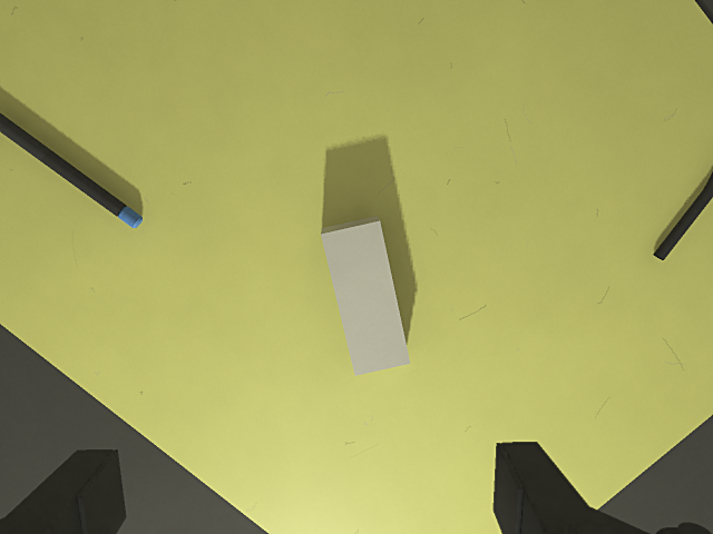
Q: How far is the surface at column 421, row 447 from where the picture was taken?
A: 30.2 cm
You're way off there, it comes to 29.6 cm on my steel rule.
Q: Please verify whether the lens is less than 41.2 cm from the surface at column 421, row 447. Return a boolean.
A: True
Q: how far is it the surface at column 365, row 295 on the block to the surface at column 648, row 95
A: 16.8 cm
